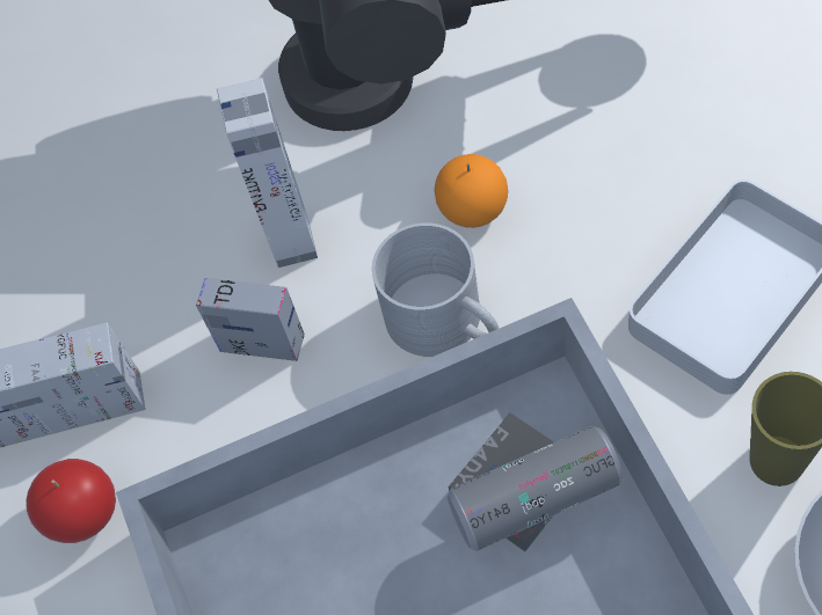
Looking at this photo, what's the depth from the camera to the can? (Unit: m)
I'd estimate 0.988 metres.

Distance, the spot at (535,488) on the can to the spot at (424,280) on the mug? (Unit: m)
Close to 0.27 metres.

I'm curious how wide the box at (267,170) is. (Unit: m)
Around 0.04 metres across.

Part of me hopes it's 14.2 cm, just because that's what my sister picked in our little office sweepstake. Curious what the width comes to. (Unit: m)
My estimate is 0.04 metres.

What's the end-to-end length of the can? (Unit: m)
0.136 metres.

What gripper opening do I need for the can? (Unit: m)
Roughly 0.052 metres.

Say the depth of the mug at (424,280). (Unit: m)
Estimated at 1.172 metres.

